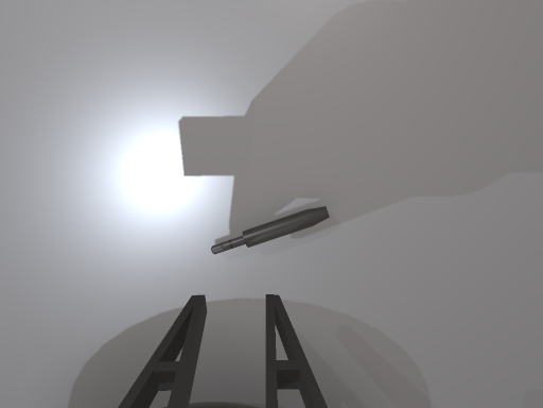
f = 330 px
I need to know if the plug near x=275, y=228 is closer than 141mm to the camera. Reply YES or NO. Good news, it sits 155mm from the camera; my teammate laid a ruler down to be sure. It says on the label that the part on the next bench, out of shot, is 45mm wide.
NO
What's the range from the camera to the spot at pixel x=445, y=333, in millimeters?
198
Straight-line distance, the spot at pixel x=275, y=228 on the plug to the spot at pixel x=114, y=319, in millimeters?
110
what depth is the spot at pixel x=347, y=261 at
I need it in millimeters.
174
